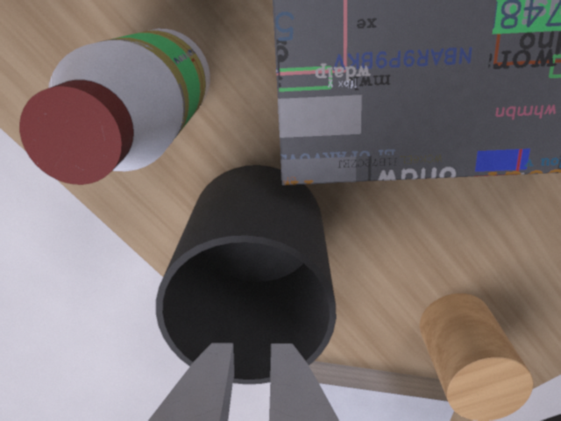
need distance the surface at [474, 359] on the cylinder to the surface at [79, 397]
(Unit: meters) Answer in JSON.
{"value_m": 0.275}
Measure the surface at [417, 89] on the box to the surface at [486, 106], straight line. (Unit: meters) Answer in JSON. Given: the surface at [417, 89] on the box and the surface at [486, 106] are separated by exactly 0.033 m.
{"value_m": 0.033}
